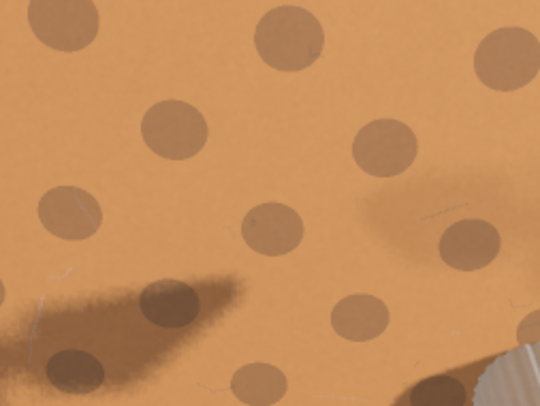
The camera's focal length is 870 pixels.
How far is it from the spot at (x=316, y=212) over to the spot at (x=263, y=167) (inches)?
0.7

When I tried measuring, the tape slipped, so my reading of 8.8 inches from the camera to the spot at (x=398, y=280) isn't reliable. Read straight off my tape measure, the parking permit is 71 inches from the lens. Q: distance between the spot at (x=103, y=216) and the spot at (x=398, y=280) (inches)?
2.8

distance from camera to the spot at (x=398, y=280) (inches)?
8.2

